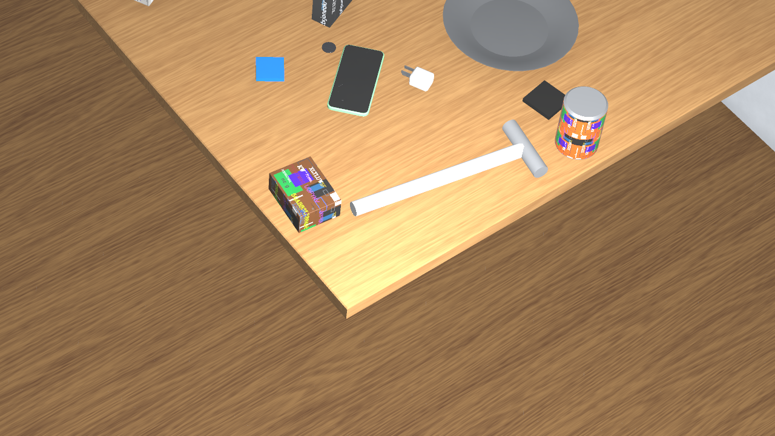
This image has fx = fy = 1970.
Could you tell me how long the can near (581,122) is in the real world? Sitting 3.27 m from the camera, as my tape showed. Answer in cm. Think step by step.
Distance: about 327.0 cm (given)
Endpoints: (572, 158), (589, 87)
Span in pixels = sqrt((589 - 572)^2 + (158 - 87)^2) = 73 px
True span = distance * span in pixels / focal length = 327.0 * 73 / 1970 = 12.1 cm
